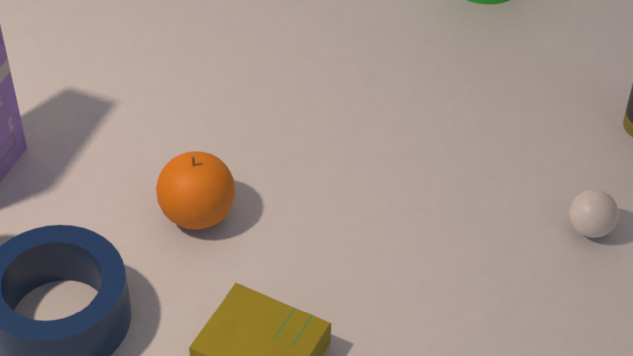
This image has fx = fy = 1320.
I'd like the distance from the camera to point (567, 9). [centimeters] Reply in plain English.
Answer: It's 130 cm away.
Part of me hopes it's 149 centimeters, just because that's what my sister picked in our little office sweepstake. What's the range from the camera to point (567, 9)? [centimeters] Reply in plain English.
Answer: Maybe 130 cm.
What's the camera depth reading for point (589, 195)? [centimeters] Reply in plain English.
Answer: Estimated at 108 cm.
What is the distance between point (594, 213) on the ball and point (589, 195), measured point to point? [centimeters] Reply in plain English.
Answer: Estimated: 1.7 cm.
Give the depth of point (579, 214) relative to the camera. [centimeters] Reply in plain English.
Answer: Estimated at 107.8 cm.
